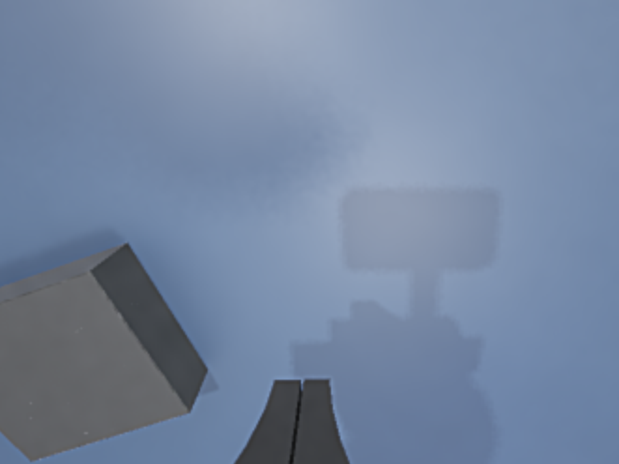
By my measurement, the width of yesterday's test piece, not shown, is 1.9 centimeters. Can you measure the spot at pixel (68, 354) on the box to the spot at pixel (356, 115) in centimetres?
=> 19.2 centimeters
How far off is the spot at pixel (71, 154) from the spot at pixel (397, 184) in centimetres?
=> 16.7 centimeters
